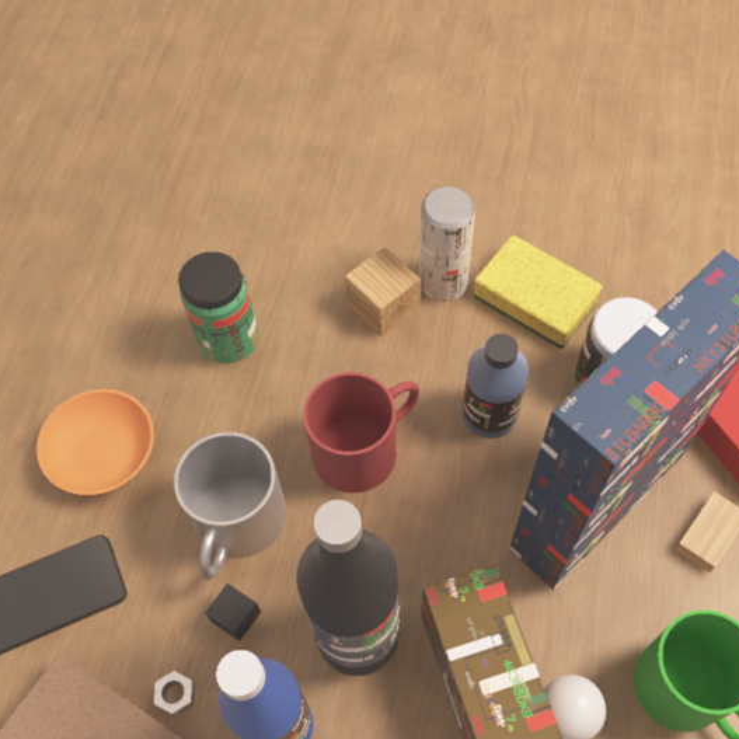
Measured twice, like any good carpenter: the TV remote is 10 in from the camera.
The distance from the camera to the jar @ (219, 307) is 35.8 in.
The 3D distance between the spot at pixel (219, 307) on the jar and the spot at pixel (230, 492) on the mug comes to 7.1 in.
